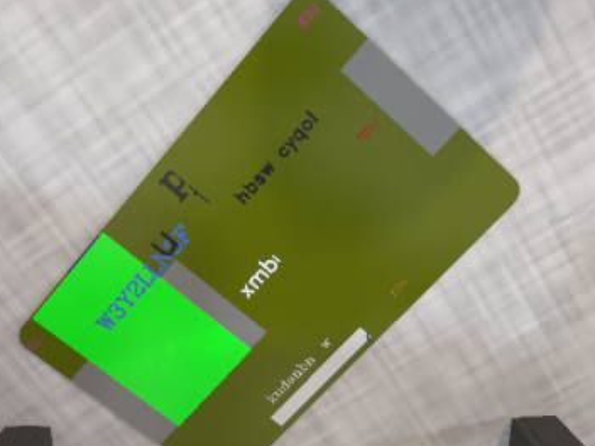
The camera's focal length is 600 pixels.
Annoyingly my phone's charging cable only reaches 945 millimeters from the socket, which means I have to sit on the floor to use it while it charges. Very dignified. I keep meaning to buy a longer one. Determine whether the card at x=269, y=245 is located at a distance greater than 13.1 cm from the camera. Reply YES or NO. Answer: NO.
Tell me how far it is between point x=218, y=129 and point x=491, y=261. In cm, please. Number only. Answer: 5.7
